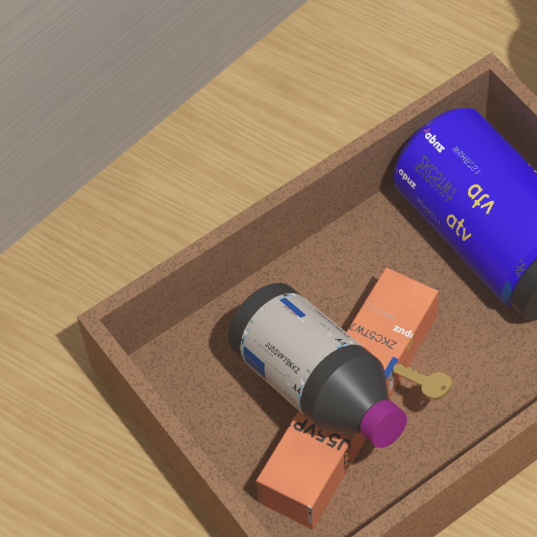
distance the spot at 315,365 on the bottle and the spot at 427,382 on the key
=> 0.3 ft
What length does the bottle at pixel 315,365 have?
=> 0.5 ft
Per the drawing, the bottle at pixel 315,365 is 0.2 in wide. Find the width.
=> It looks closer to 0.2 ft, so I'd double-check that 0.2 in.
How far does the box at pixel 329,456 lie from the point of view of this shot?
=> 4 ft
